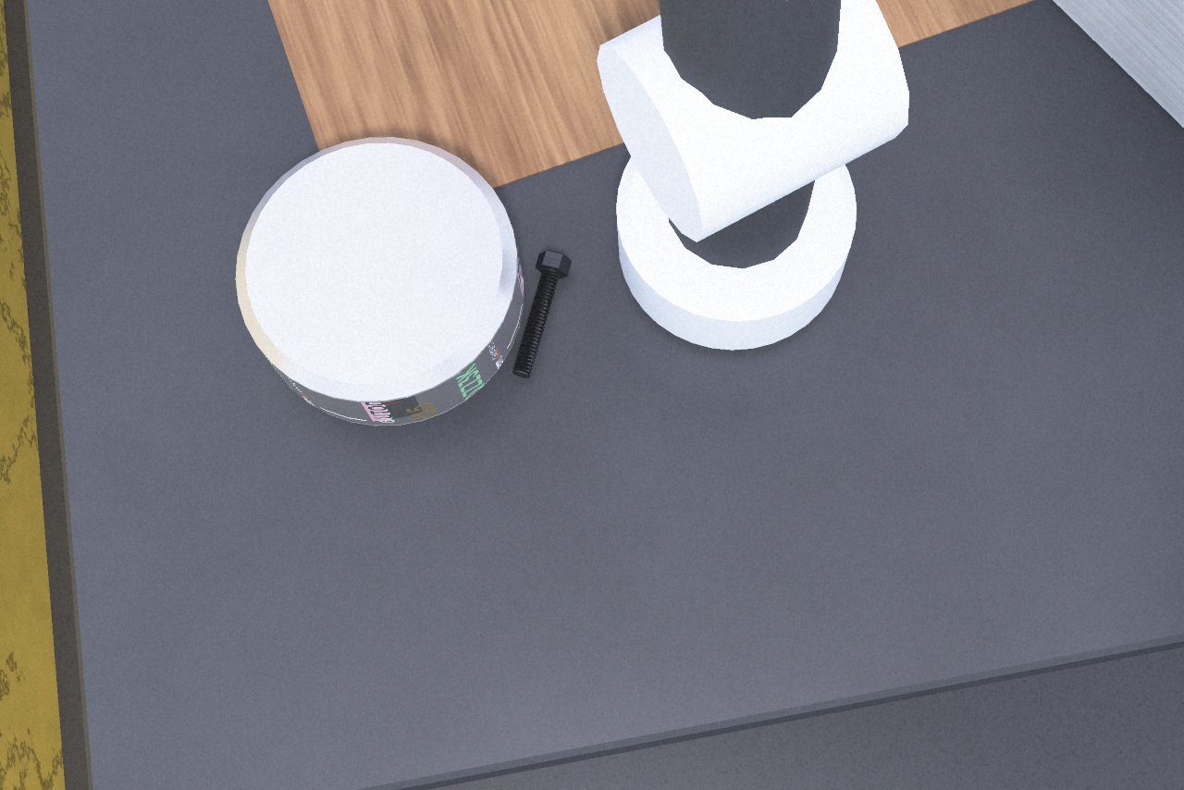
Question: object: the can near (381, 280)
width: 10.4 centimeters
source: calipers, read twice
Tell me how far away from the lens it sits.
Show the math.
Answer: Physical span ~ 10.4 cm (your figure)
Edges: (247, 326), (515, 237)
Span in the image = sqrt((515 - 247)**2 + (326 - 237)**2) = 282 px
Focal length ~ 1540 px
Depth = focal length * physical span / span in the image = 1540 * 10.4 / 282 = 56.8 cm
